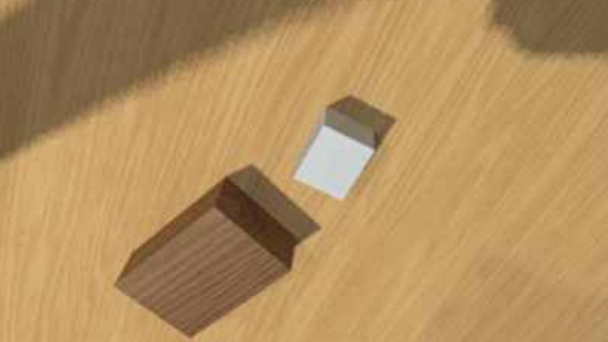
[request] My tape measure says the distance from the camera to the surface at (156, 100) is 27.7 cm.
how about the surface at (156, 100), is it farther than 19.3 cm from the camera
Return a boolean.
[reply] true
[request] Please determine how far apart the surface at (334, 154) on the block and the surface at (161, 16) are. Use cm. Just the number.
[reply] 10.4
